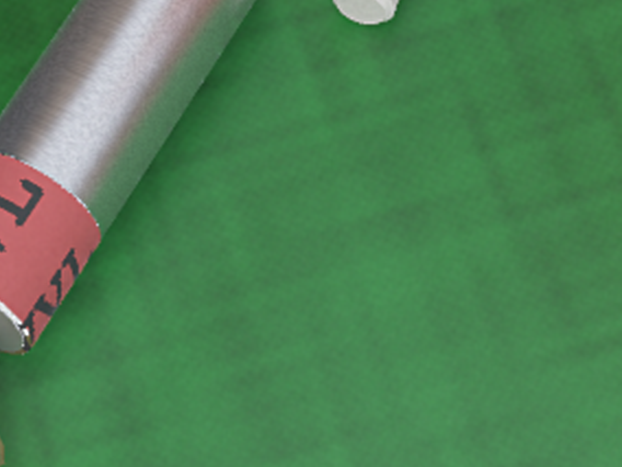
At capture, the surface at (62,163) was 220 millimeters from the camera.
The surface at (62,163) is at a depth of 220 millimeters.
